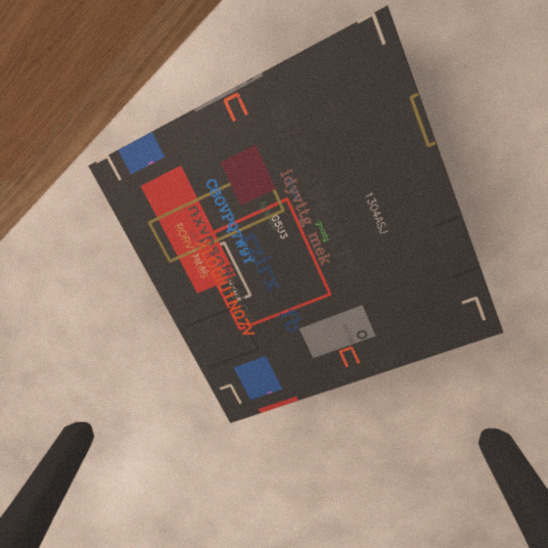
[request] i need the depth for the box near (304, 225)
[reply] The z-distance from the camera to the box near (304, 225) is 276 millimeters.
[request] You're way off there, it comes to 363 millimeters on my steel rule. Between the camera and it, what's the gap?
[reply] The camera sees the box near (304, 225) at a depth of 363 millimeters.
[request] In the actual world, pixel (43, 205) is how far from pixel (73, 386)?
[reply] The direct distance between pixel (43, 205) and pixel (73, 386) works out to 248 millimeters.
